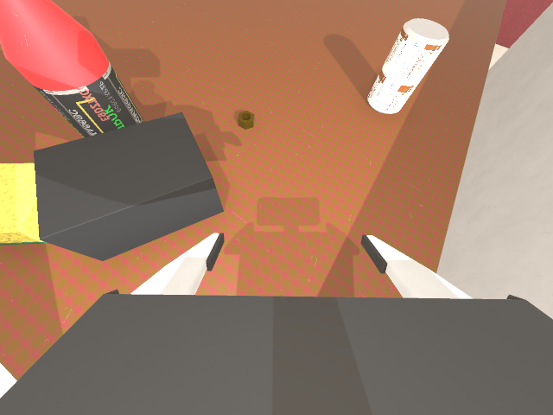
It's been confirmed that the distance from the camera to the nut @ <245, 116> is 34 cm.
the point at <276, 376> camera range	3.5 cm
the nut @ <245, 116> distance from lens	34 cm
